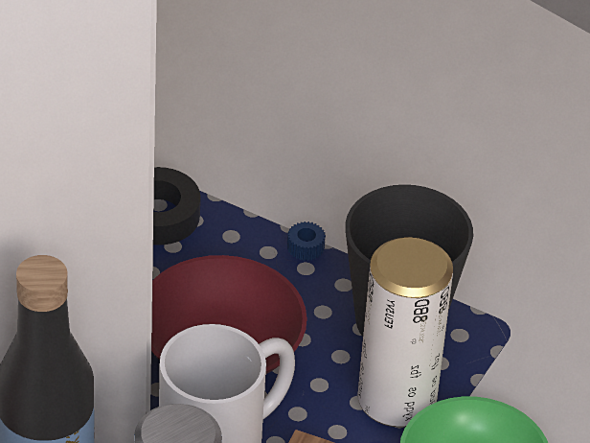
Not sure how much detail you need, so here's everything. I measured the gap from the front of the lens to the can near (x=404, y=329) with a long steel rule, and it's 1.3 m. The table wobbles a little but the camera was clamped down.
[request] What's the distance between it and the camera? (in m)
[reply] 1.3 m.
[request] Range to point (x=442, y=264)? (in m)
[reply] 1.3 m.
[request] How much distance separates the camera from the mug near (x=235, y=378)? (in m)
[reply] 1.31 m.
